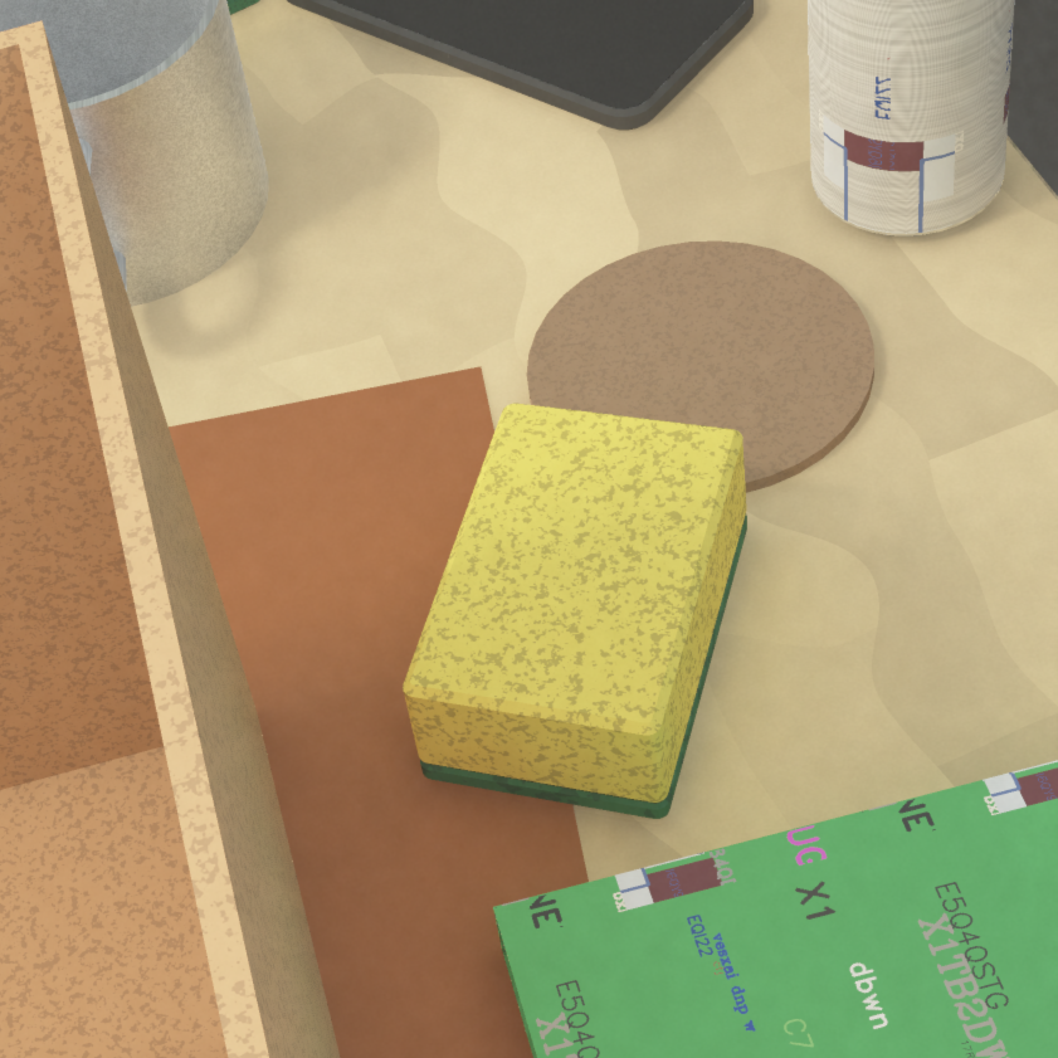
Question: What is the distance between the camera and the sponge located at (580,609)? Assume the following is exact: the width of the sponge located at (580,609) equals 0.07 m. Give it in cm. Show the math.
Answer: True size = 7.0 cm (from the question)
Edges: (446, 567), (716, 641)
Apparent size = √((716 - 446)² + (641 - 567)²) = 280 px
Focal length ≈ 2490 px
Depth = focal length · true size / apparent size = 2490 · 7.0 / 280 = 62.2 cm
